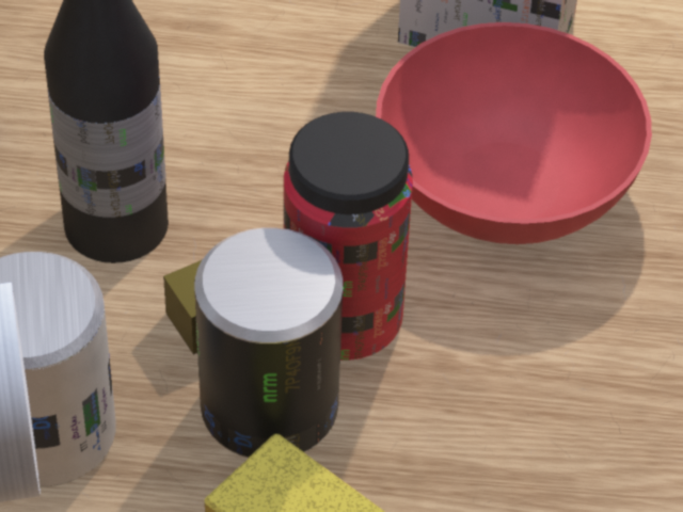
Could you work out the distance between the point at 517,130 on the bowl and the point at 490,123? The direct distance between the point at 517,130 on the bowl and the point at 490,123 works out to 17 mm.
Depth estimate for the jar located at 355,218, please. The distance from the camera to the jar located at 355,218 is 1078 mm.
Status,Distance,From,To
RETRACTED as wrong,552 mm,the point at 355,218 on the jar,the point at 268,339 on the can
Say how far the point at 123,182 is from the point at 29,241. A straight line from the point at 123,182 to the point at 29,241 would be 90 mm long.
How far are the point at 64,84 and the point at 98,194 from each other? Going straight from the point at 64,84 to the point at 98,194 covers 81 mm.
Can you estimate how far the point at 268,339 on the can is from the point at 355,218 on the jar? Measured in 3D, the distance from the point at 355,218 on the jar to the point at 268,339 on the can is 81 mm.
